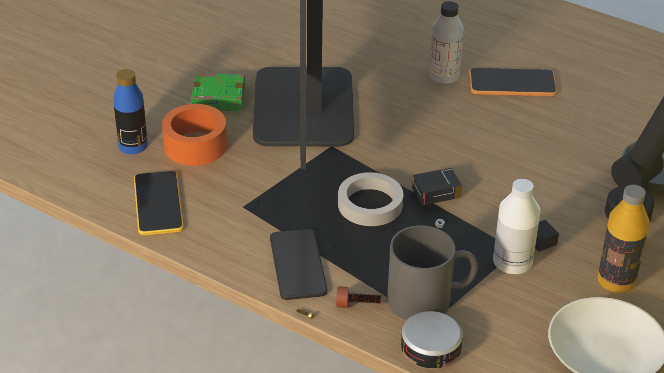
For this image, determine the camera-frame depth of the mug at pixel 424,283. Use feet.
Its depth is about 6.2 ft.
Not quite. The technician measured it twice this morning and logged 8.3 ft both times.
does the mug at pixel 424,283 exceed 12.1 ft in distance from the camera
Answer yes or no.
no
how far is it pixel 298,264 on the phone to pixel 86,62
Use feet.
Straight line: 2.9 ft.
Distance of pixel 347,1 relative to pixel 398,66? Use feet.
1 ft
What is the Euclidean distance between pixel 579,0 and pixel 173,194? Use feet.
I get 9.4 ft.
